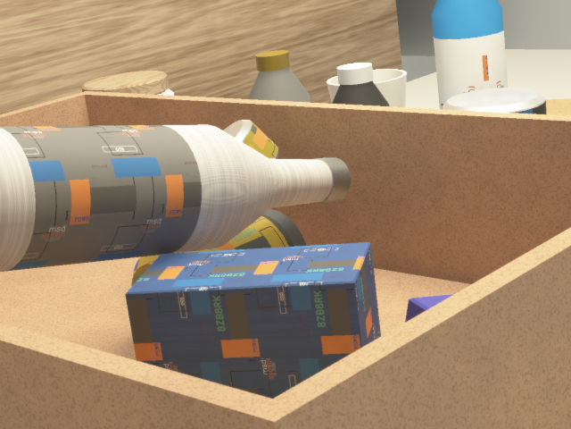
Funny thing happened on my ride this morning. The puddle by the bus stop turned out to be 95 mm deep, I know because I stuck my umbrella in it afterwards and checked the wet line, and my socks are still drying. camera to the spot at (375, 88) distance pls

Along the camera's viewing axis, the spot at (375, 88) is 1023 mm out.

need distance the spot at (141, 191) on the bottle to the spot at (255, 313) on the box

From the spot at (141, 191) on the bottle to the spot at (255, 313) on the box it is 92 mm.

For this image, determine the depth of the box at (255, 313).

Measured from the camera, the box at (255, 313) is 631 mm away.

